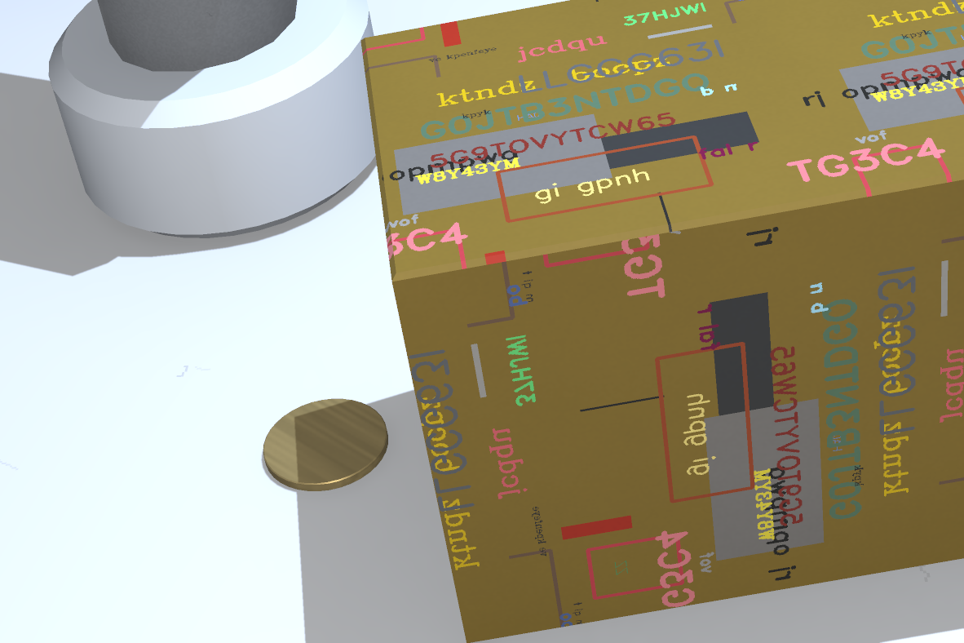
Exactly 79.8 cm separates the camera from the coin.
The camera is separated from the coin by 79.8 cm.
